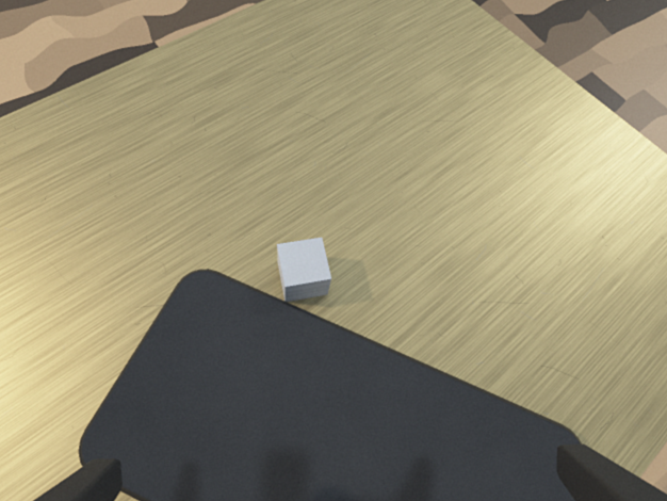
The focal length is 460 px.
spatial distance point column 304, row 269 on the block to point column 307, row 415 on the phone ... 51 millimetres
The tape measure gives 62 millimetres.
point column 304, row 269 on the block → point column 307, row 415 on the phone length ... 62 millimetres
